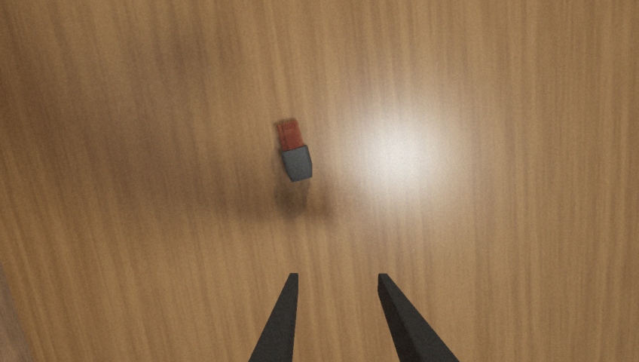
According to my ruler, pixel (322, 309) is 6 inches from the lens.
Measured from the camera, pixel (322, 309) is 6 inches away.
